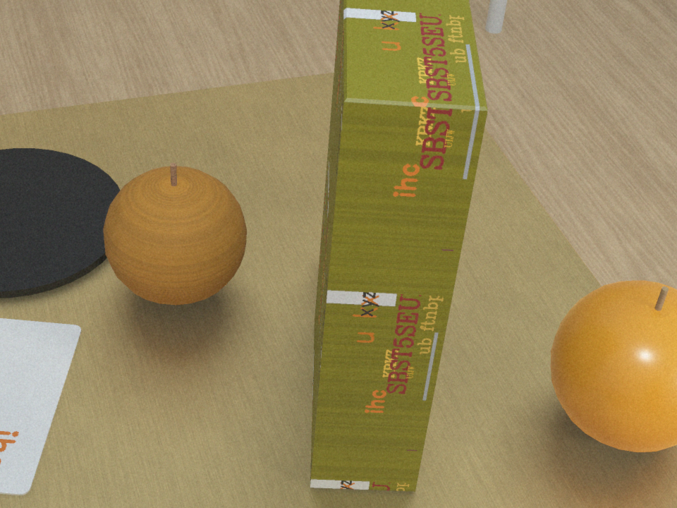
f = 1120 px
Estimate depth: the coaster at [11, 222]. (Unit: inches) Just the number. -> 20.2
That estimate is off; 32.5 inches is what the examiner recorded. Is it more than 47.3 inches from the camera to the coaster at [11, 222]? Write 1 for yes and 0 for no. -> 0
